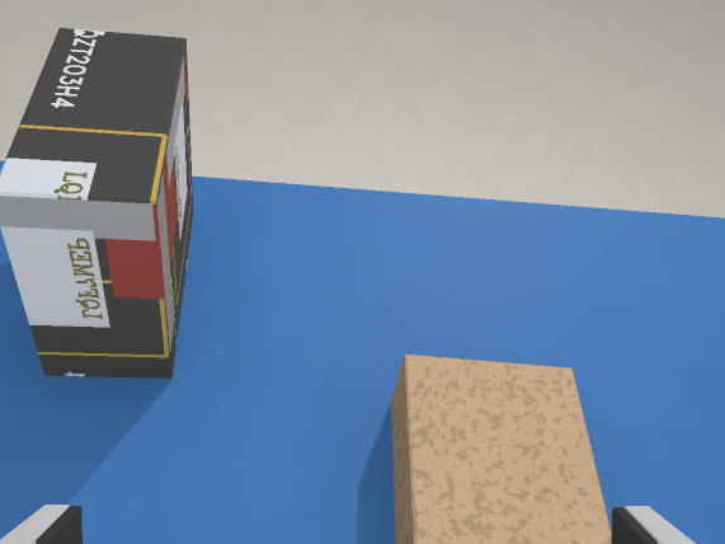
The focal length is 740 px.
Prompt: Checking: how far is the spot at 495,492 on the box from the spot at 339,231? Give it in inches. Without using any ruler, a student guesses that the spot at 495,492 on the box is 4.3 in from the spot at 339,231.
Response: About 5.9 in

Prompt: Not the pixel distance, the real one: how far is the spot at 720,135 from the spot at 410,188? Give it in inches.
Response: About 30.1 in

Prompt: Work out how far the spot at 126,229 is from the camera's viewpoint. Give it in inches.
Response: About 8.5 in

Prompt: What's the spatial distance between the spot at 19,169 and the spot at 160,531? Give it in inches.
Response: About 4.6 in

